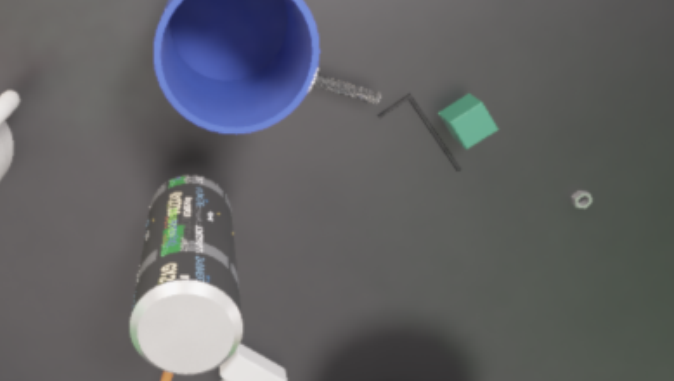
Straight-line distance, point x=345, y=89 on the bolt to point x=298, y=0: 11 cm.
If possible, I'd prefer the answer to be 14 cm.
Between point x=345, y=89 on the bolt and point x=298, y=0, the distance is 11 cm.
